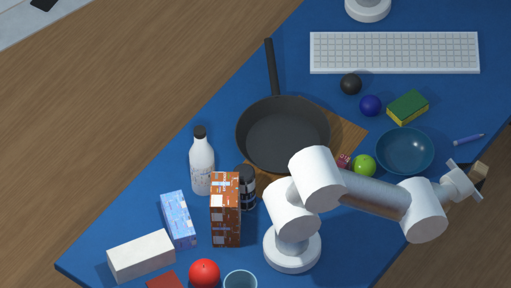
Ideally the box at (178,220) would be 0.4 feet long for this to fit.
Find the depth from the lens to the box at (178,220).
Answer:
Roughly 14.5 feet.
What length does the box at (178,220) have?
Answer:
I'd put the box at (178,220) at 0.5 feet.
